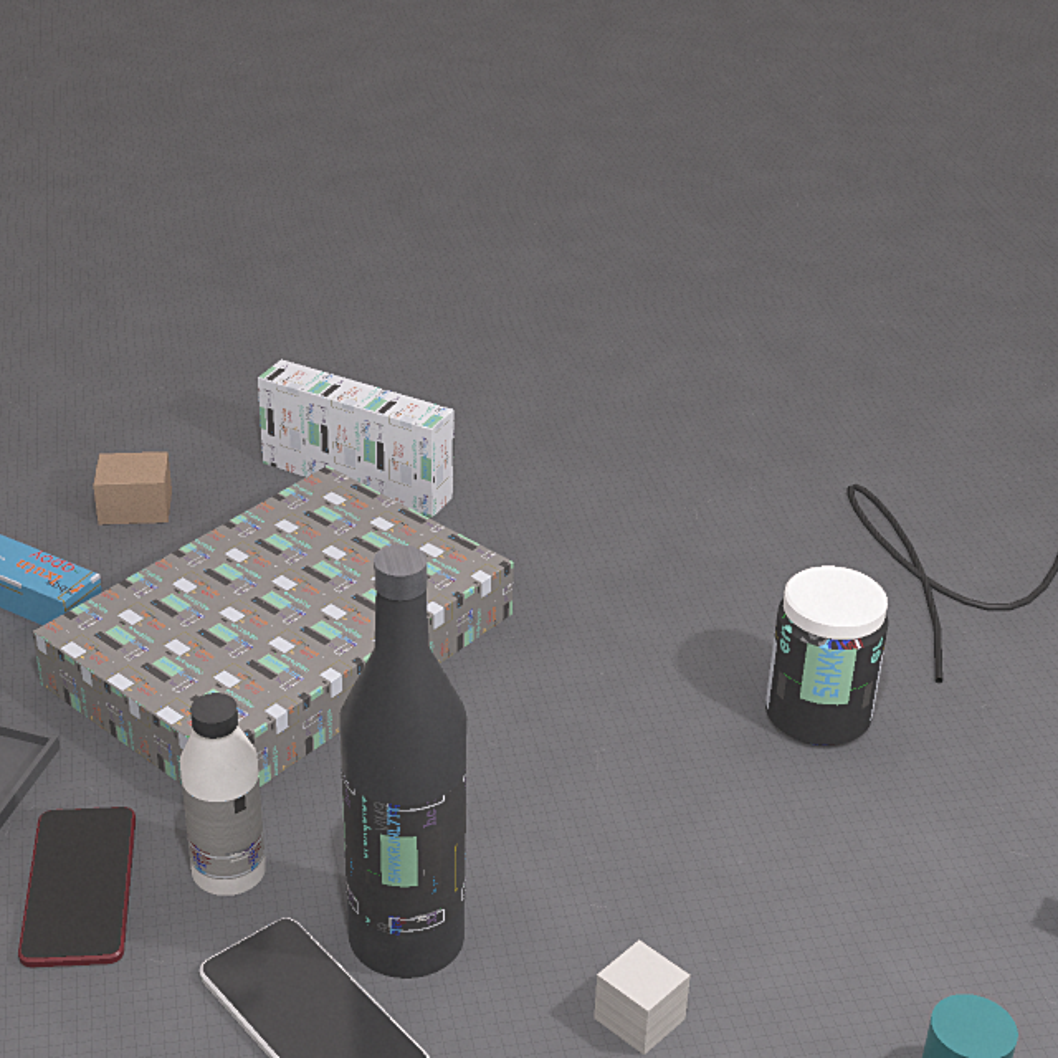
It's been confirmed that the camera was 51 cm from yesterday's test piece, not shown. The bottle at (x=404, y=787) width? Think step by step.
Distance ≈ 108.8 cm
Edges: (341, 762), (465, 762)
Apparent size = 465 - 341 = 124 px
Focal length ≈ 1830 px
Real size = distance · apparent size / focal length = 108.8 · 124 / 1830 = 7.4 cm
